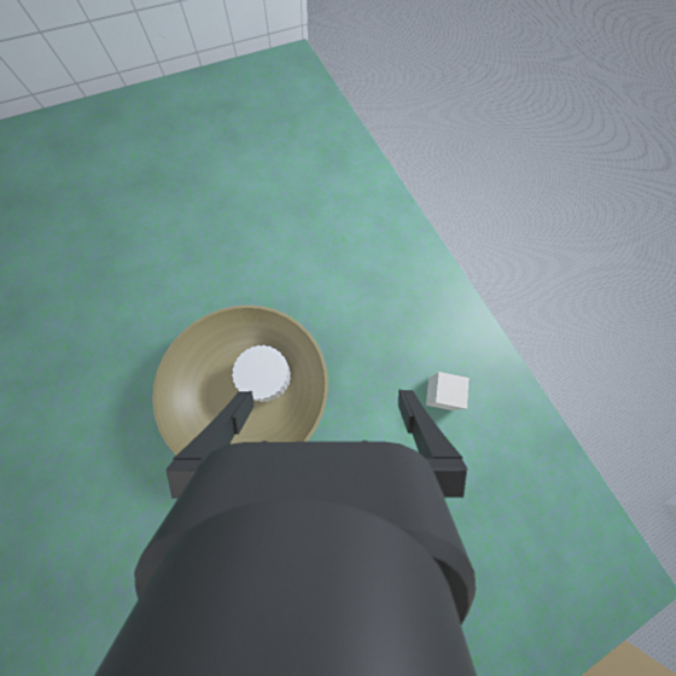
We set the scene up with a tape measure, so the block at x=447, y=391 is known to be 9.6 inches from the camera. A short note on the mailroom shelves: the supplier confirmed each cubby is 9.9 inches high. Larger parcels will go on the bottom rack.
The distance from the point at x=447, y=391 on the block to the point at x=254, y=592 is 9.1 inches.
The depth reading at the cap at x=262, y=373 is 9.3 inches.
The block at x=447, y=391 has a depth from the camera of 9.6 inches.
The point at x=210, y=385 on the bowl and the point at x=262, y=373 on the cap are 2.1 inches apart.
